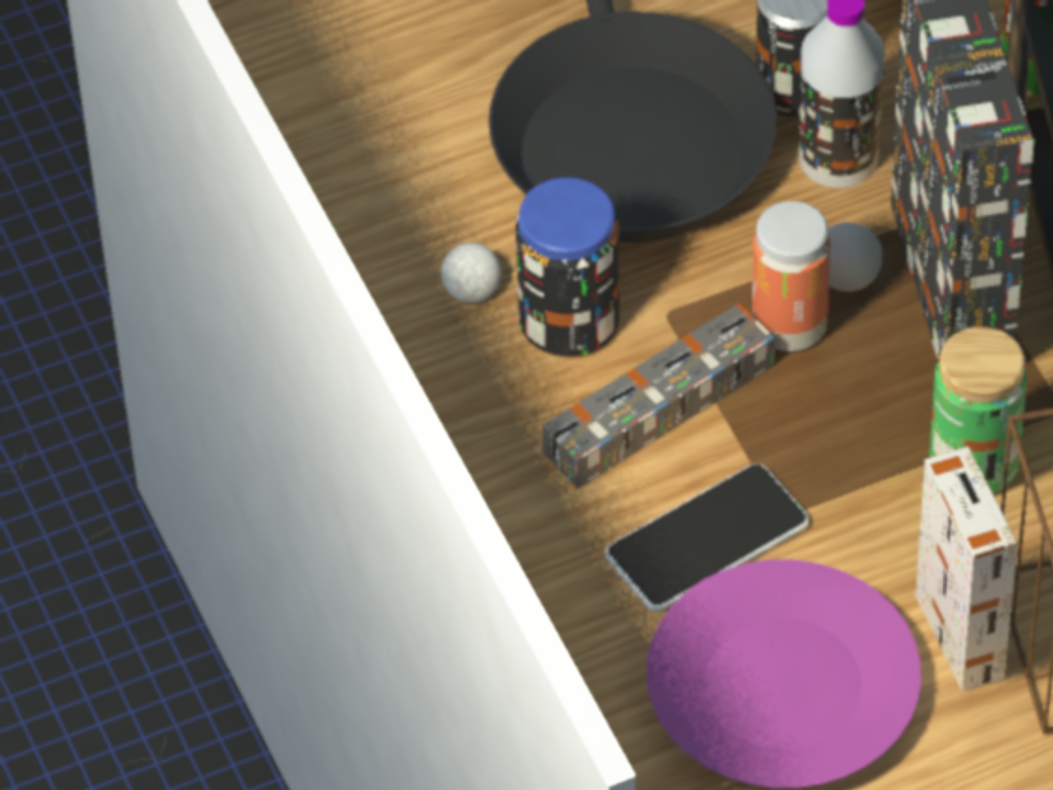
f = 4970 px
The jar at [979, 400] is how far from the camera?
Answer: 12.7 feet.
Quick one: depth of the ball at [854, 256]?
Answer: 13.3 feet.
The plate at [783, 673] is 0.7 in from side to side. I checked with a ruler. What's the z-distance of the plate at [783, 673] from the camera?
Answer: 12.7 feet.
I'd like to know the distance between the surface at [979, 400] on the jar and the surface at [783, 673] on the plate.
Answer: 0.9 feet.
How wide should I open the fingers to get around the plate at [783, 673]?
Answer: About 0.7 feet, going by the photo. Is 0.7 in a typo?
